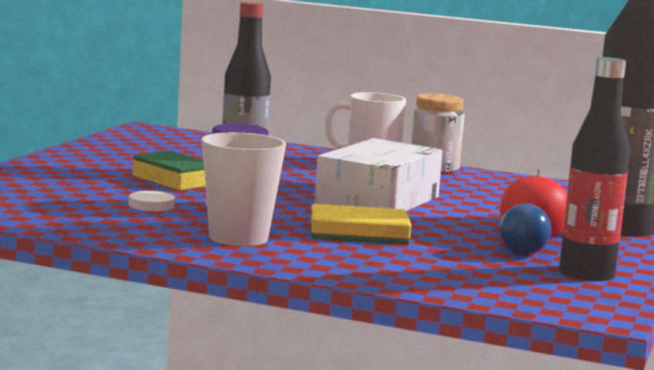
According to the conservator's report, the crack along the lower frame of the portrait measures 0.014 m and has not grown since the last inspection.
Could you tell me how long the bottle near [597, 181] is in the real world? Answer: Along its longest axis, the bottle near [597, 181] measures 0.23 m.
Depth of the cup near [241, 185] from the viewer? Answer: The cup near [241, 185] sits 1.47 m from the camera.
